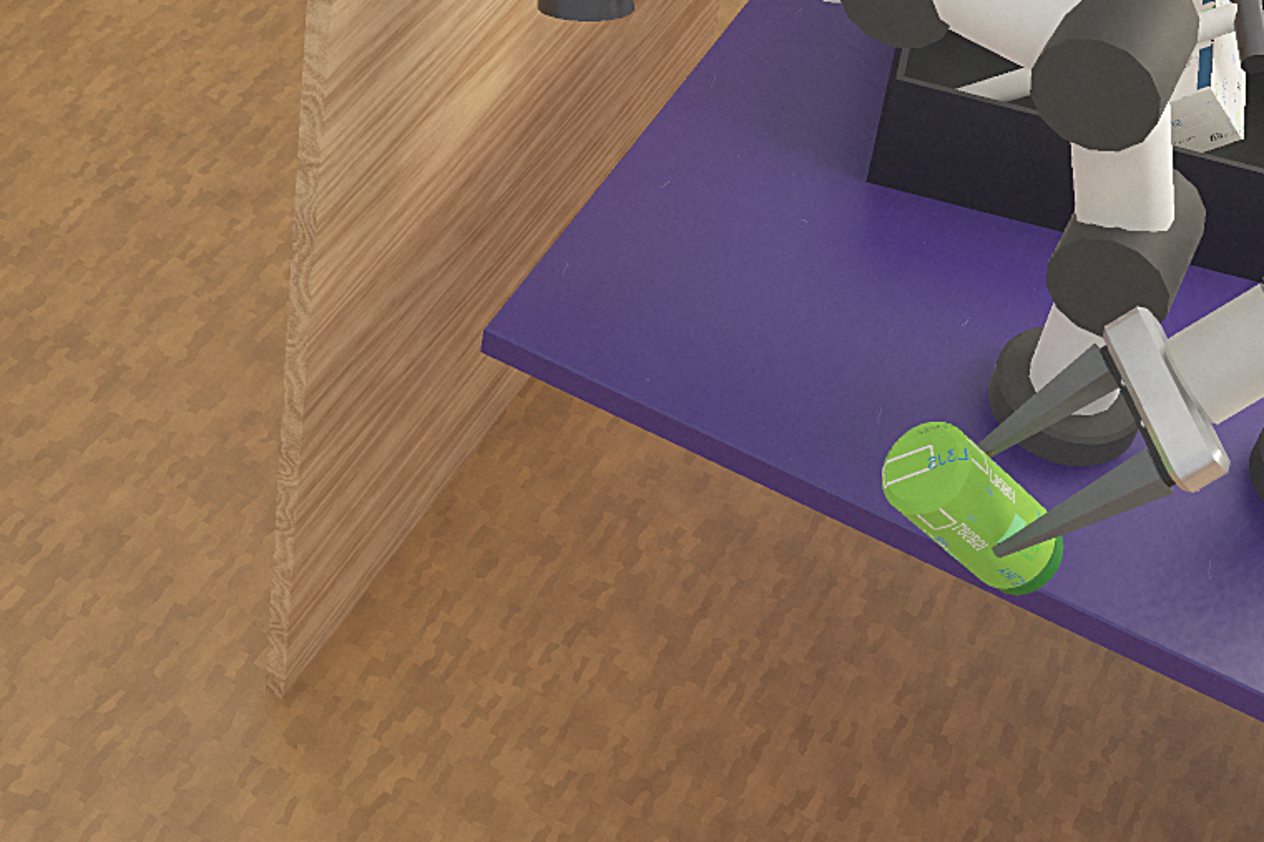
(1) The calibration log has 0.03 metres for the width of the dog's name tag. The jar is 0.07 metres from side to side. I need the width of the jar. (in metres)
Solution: 0.07 metres
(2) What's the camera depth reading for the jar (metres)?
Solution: 1.68 metres
